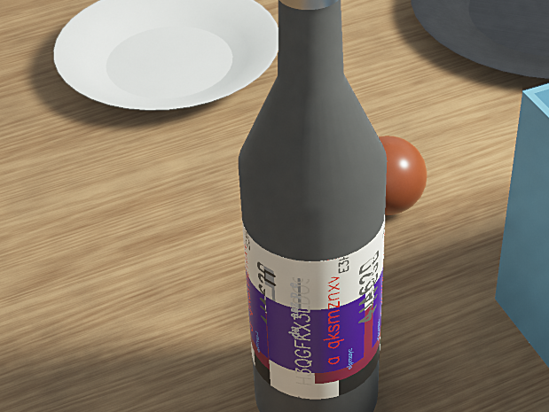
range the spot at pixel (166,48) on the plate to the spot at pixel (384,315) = 36 cm
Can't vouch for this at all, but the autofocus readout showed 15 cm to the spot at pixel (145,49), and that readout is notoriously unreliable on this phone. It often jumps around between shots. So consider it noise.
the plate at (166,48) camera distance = 99 cm
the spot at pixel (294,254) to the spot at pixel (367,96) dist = 38 cm
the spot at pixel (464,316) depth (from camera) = 75 cm
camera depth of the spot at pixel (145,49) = 99 cm
